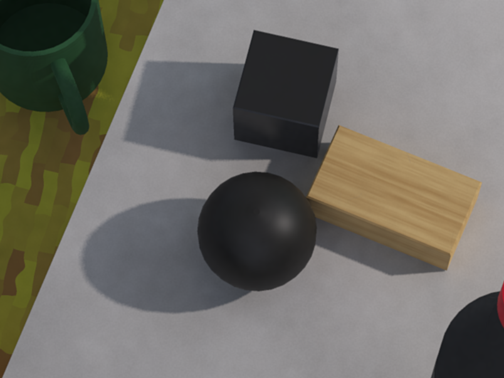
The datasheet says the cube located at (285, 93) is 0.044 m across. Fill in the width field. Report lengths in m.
0.044 m.

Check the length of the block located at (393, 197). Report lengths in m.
0.074 m.

